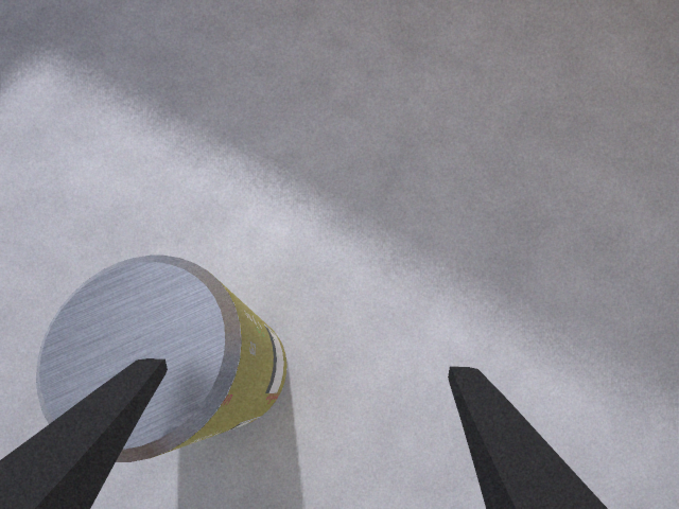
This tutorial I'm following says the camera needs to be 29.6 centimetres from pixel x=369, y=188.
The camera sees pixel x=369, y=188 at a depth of 27.8 centimetres.
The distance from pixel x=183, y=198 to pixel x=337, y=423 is 19 centimetres.
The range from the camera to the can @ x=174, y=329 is 12.1 centimetres.
